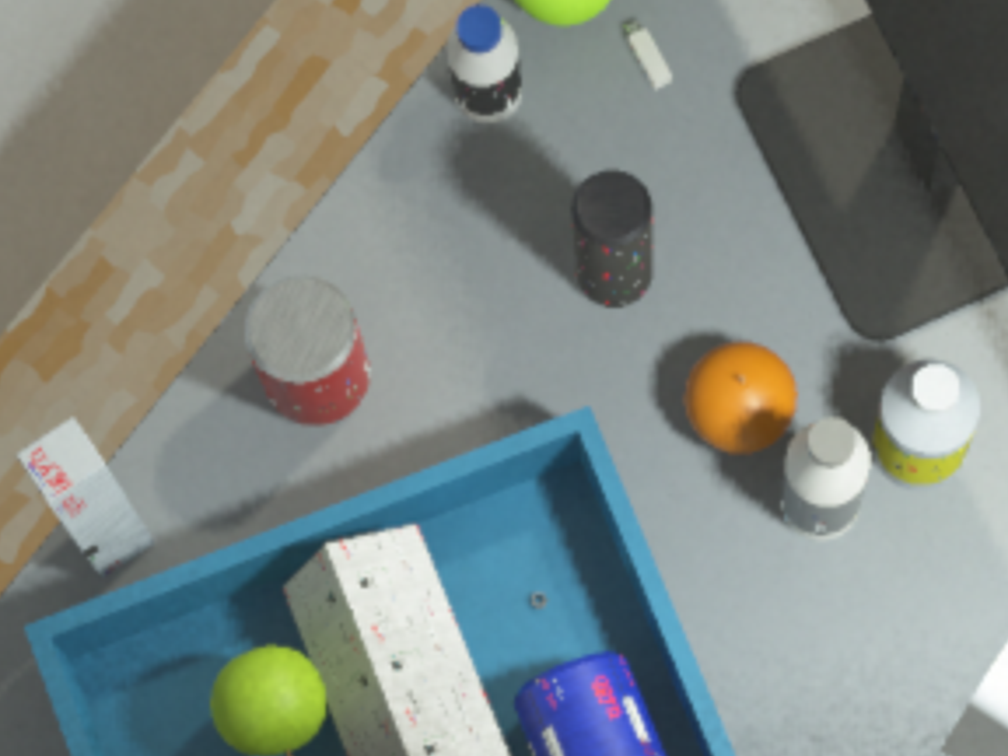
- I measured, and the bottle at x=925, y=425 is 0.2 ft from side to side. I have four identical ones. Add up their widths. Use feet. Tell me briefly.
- That comes to 0.8 ft.
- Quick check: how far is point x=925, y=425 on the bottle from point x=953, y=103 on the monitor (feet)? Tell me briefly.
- It comes to 0.7 ft.
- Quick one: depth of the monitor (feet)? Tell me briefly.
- 6.5 ft.
